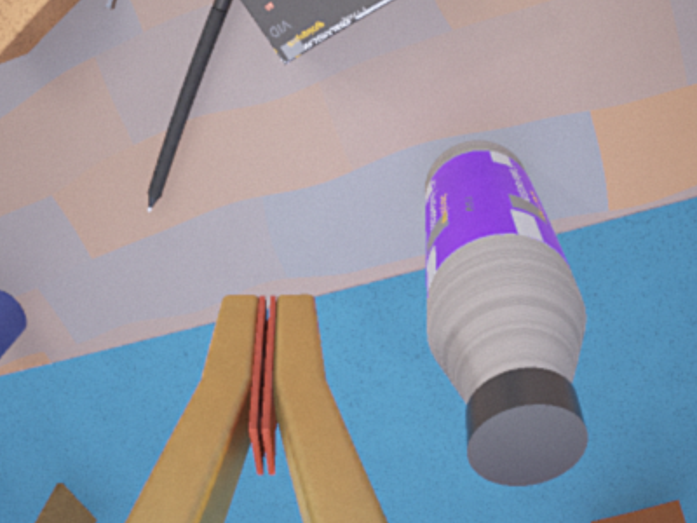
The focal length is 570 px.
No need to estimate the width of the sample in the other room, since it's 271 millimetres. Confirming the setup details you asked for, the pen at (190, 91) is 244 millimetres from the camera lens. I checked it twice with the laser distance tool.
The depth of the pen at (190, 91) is 244 millimetres.
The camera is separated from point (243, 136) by 261 millimetres.
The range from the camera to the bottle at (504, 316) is 144 millimetres.
